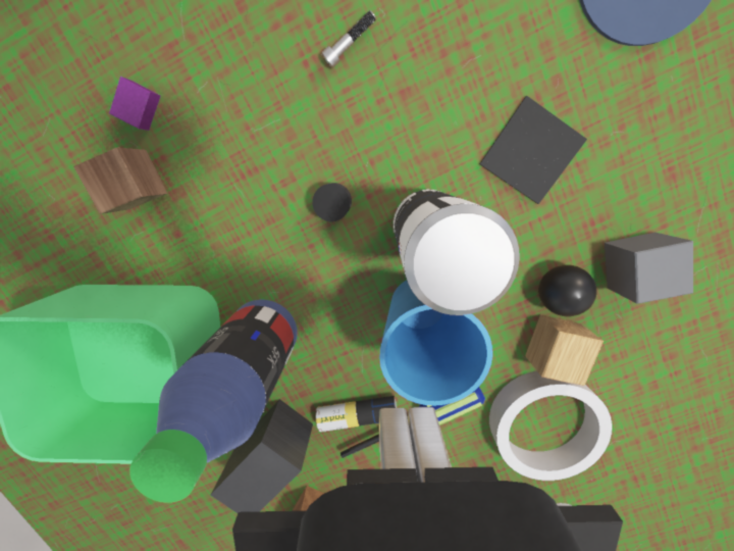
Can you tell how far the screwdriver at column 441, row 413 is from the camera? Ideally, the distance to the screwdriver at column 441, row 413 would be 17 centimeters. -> ~32.2 centimeters
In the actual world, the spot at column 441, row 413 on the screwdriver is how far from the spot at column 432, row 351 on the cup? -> ~7 centimeters
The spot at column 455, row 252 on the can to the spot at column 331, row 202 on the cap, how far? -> ~13.2 centimeters
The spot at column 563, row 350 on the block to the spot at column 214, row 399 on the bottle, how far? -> ~24.6 centimeters
